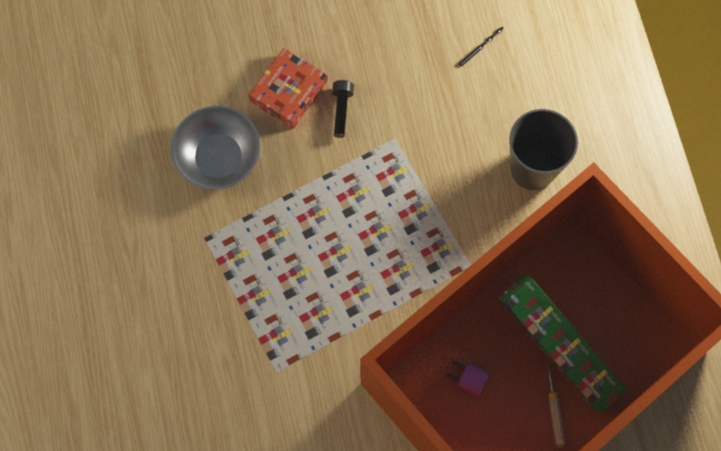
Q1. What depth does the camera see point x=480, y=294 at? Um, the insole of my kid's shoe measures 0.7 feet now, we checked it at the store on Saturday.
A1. Point x=480, y=294 sits about 5.6 feet away.

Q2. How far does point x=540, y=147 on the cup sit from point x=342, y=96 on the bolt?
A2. ~0.9 feet

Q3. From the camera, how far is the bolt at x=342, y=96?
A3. Looks like 5.8 feet.

